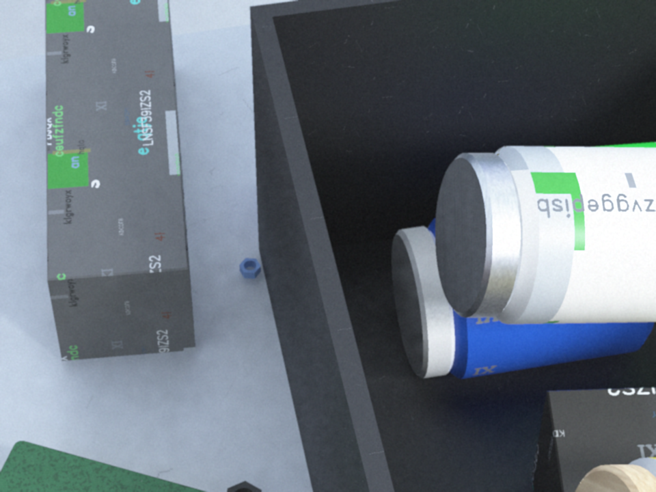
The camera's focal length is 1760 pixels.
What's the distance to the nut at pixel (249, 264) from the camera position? 91 centimetres, roughly.
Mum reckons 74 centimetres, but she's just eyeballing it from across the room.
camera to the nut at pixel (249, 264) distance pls That's 91 centimetres.
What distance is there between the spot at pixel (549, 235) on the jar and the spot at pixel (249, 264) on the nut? 26 centimetres or so.
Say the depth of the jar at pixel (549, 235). 69 centimetres.
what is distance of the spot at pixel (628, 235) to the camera Its depth is about 70 centimetres.
